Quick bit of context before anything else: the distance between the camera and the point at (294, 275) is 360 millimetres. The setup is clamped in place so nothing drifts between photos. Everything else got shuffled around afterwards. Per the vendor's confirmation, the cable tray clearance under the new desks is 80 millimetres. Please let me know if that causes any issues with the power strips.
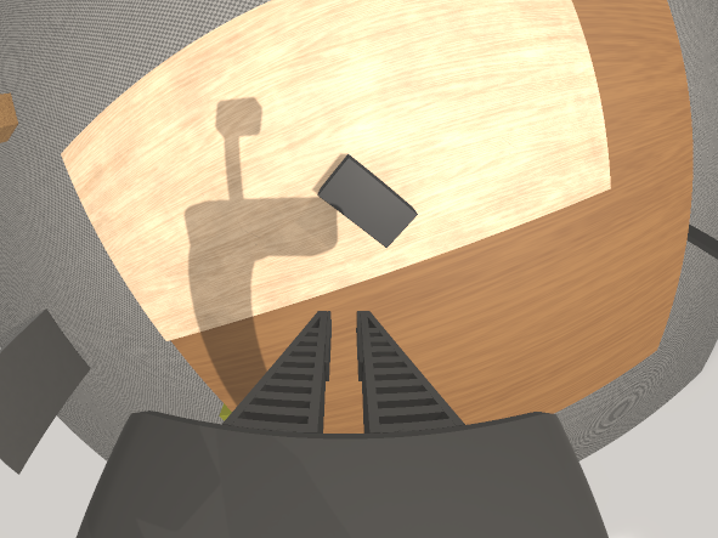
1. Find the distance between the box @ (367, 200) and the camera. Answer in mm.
292 millimetres.
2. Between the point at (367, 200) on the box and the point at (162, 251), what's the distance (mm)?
271 millimetres.
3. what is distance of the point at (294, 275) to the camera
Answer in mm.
360 millimetres.
